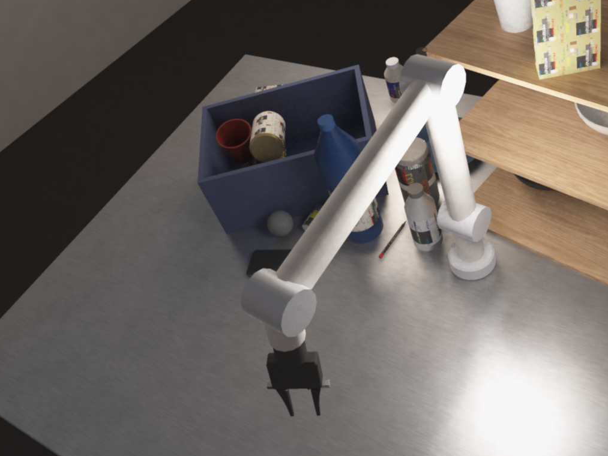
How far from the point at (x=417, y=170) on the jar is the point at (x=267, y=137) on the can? 0.33 m
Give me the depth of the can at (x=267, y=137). 1.56 m
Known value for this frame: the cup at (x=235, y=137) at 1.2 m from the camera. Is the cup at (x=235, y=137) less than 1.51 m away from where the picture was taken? yep
